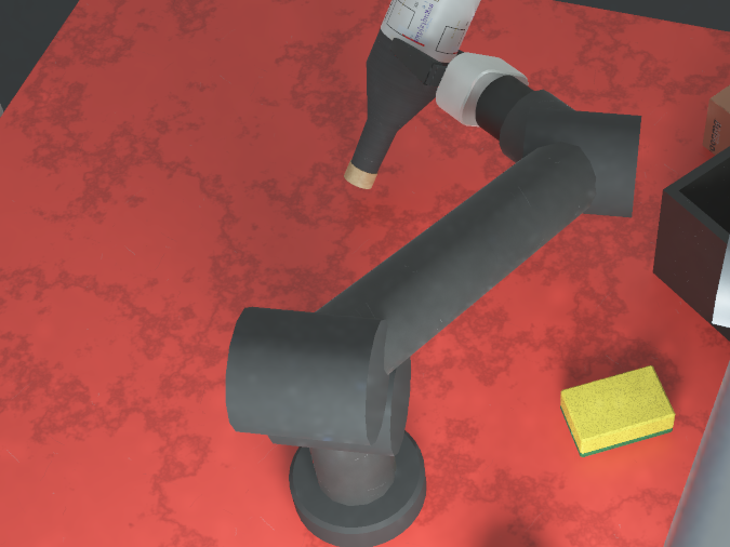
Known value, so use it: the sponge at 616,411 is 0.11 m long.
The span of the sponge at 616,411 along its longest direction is 0.11 m.
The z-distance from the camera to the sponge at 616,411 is 1.46 m.
